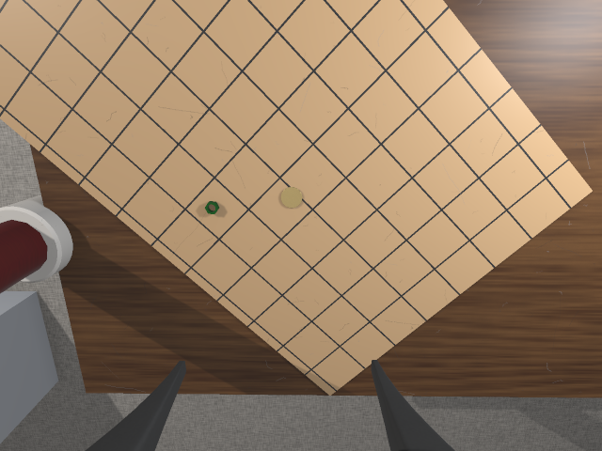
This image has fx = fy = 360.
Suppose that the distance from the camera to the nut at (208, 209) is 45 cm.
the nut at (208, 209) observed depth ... 45 cm
